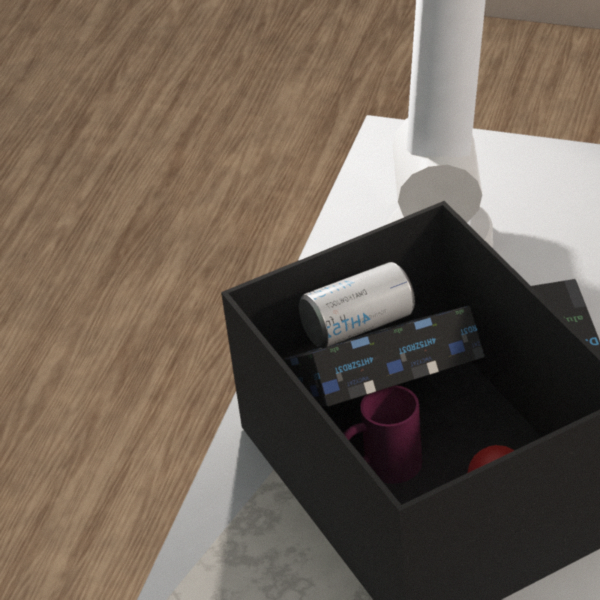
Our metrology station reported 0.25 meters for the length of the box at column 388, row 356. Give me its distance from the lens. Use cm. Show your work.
Actual size = 25.0 cm (your figure)
Edge pixels: (302, 383), (476, 331)
Size in pixels = √((476 − 302)² + (383 − 331)²) = 182 px
Focal length ≈ 1840 px
Depth = focal length × actual size ÷ size in pixels = 1840 × 25.0 ÷ 182 = 252.7 cm
